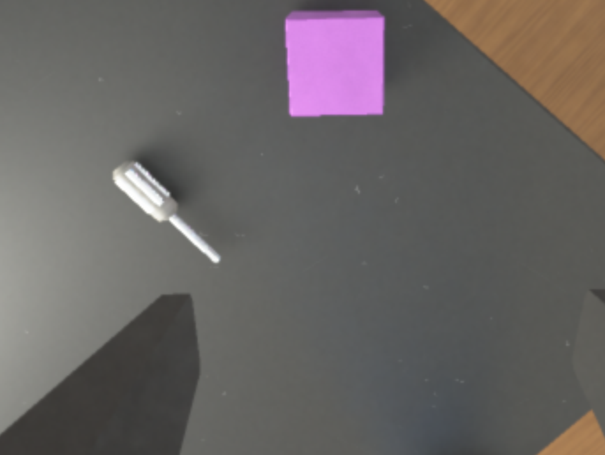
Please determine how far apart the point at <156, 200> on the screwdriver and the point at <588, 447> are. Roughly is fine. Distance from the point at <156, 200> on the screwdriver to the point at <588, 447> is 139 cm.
Straight-line distance, the point at <156, 200> on the screwdriver to the point at <588, 447>: 139 cm.

